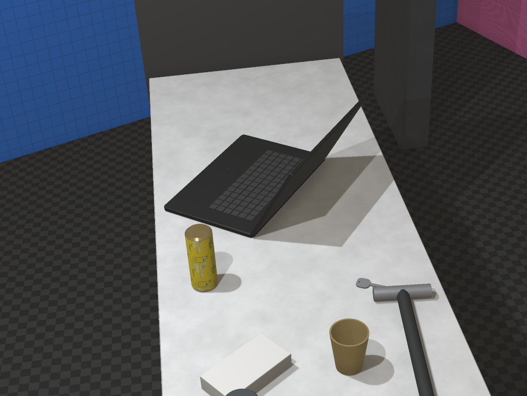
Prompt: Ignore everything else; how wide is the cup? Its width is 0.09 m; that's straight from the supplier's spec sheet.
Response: 0.09 m

